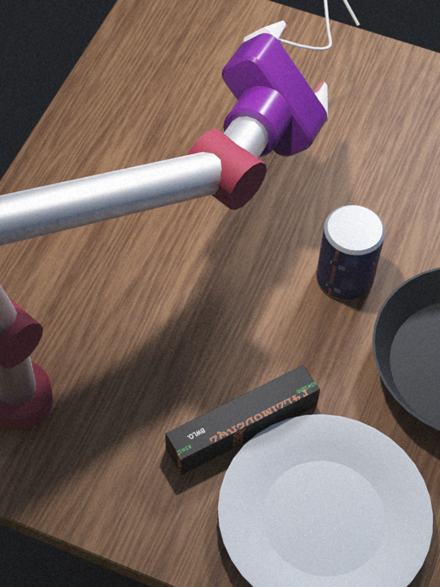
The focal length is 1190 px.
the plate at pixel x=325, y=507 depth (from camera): 1.4 m
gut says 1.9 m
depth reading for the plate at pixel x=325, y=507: 1.4 m
